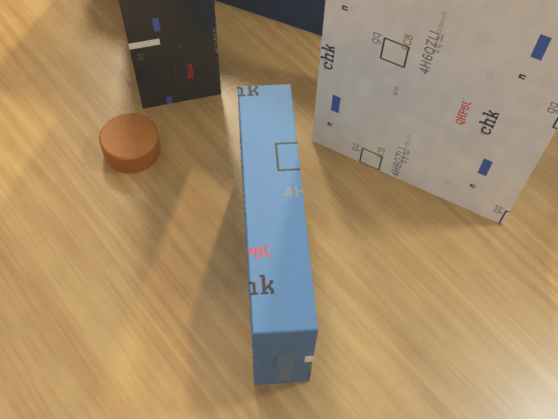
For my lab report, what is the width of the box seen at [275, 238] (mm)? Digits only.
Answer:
35
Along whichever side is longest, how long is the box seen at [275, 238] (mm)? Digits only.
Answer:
192
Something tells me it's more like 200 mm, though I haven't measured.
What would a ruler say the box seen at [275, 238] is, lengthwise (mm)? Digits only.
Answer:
192
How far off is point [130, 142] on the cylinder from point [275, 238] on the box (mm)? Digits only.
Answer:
173
